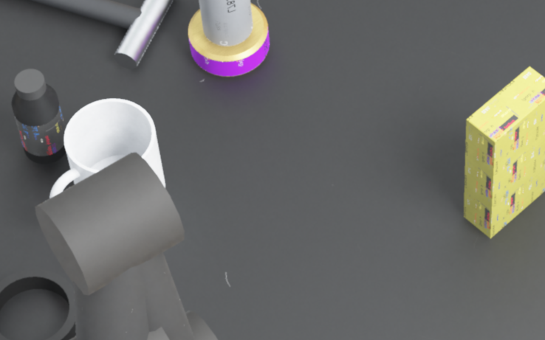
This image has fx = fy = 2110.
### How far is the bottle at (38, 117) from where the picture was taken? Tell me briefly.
Depth: 2.13m.

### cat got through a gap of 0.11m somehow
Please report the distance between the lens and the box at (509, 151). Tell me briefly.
About 2.01m from the camera.

